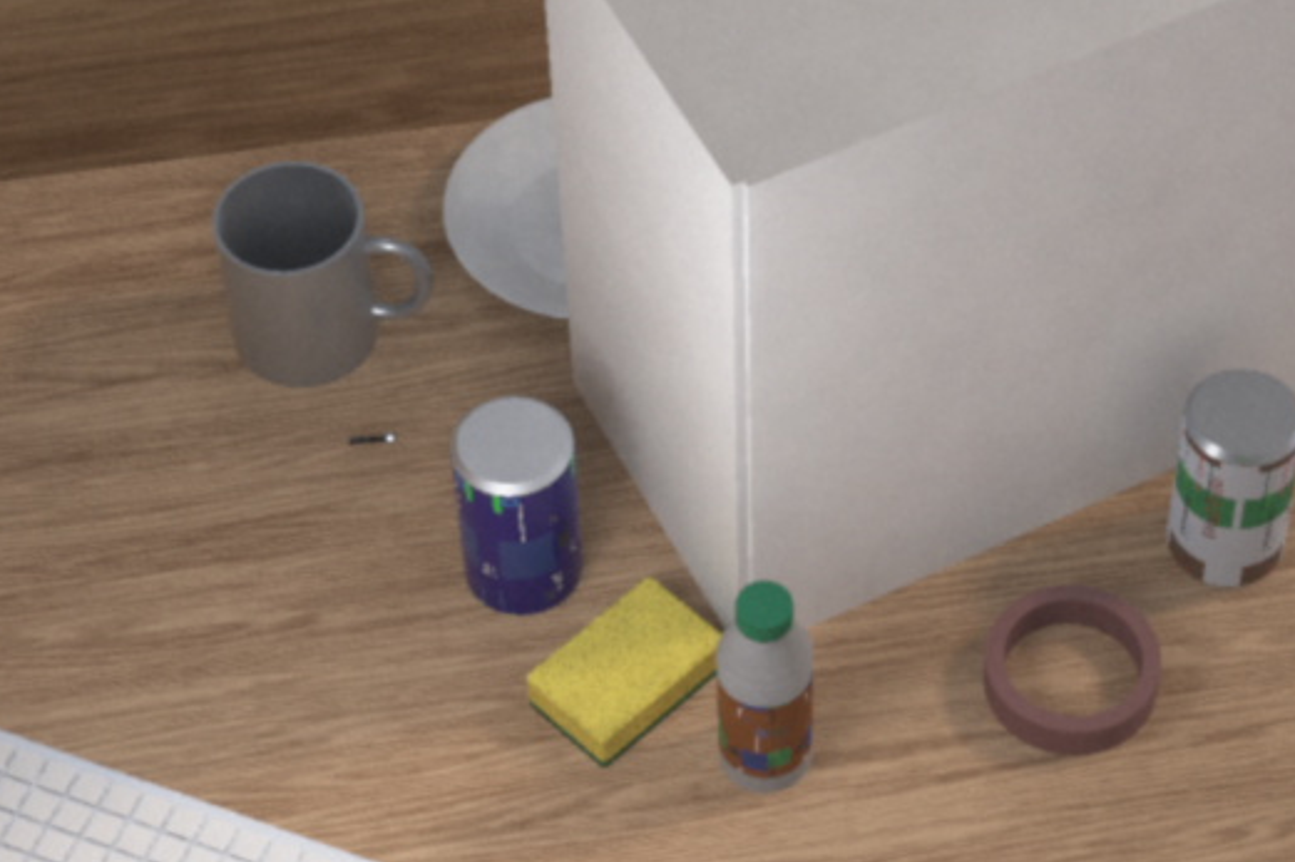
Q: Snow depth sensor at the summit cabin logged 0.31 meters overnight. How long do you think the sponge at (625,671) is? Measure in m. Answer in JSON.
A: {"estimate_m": 0.1}
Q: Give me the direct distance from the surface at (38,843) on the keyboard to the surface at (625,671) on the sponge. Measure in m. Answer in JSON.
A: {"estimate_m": 0.32}
